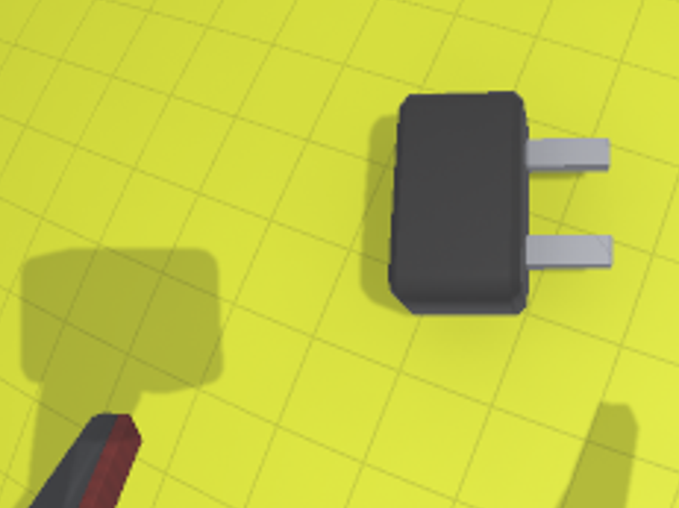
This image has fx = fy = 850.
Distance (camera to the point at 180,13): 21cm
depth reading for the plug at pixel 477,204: 15cm
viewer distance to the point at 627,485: 15cm
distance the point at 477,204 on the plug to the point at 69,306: 10.3cm
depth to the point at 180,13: 21cm
